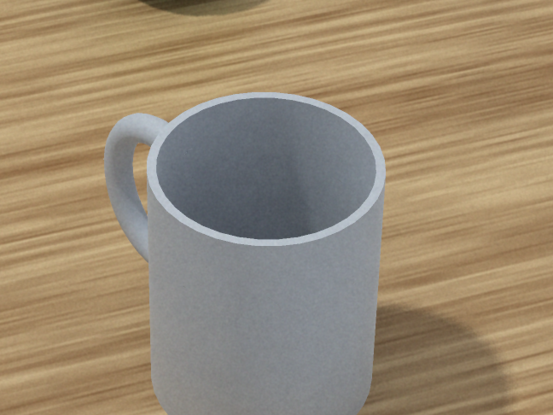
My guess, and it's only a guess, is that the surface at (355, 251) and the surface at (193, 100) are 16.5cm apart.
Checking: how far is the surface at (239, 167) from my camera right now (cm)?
76.1 cm.
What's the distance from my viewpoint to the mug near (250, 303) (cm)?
70.4 cm.
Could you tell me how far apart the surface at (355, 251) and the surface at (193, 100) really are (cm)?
19.8 cm.
